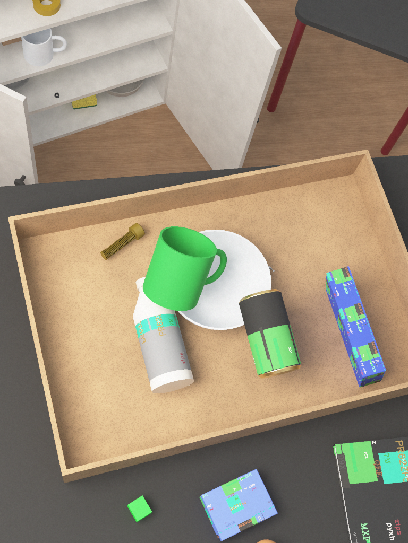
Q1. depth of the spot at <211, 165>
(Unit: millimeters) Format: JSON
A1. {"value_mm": 2447}

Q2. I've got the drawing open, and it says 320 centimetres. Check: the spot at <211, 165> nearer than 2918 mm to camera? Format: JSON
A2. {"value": false}

